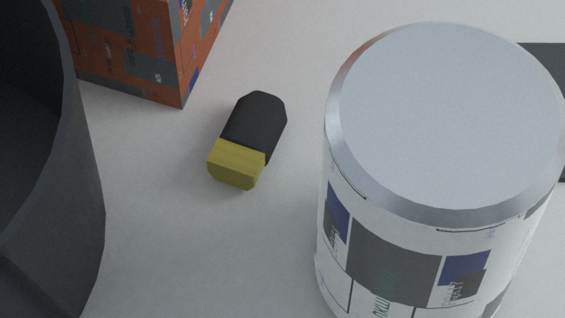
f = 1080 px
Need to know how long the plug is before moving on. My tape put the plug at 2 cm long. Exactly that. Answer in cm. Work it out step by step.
Real size = 2.0 cm (your figure)
No estimate is needed, so the answer is 2.0 cm.
